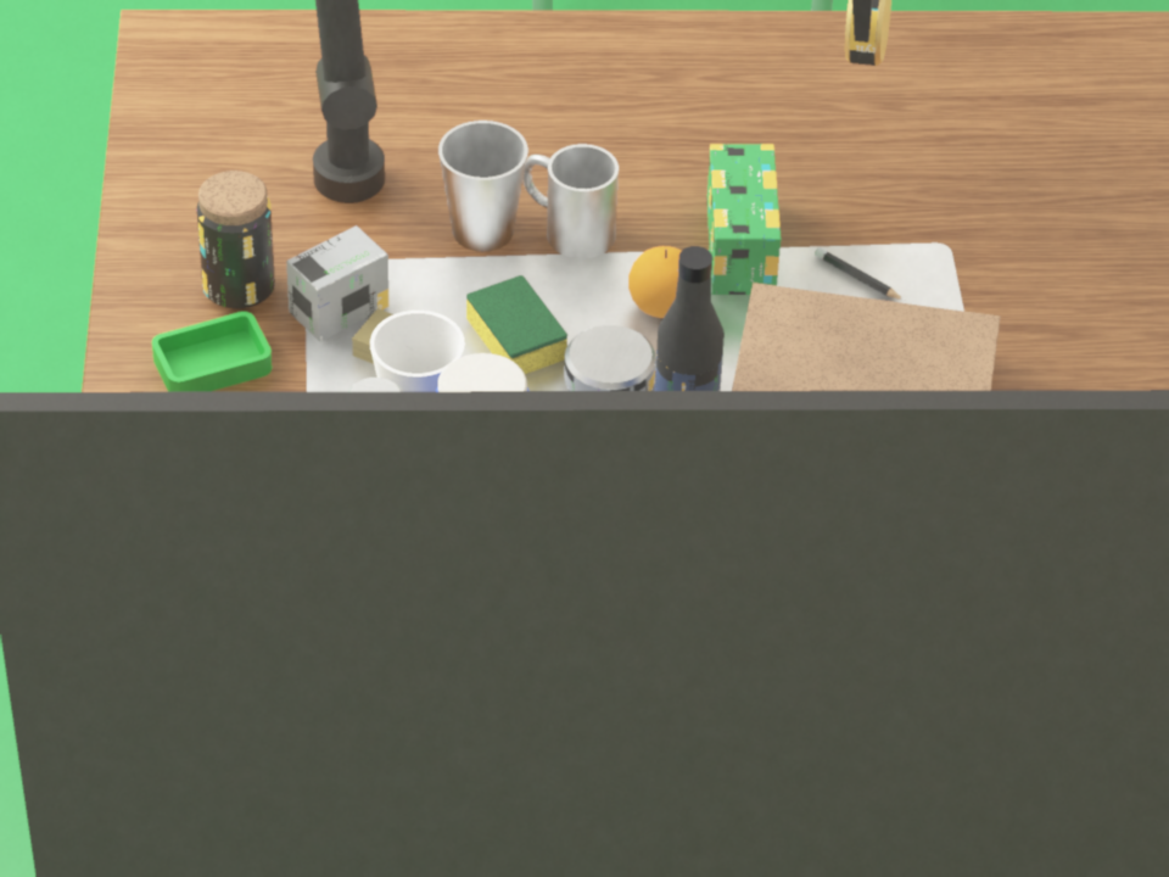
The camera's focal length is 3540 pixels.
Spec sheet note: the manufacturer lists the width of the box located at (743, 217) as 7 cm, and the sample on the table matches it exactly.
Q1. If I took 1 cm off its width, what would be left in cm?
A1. That comes to 6 cm.

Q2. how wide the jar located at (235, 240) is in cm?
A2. 7 cm

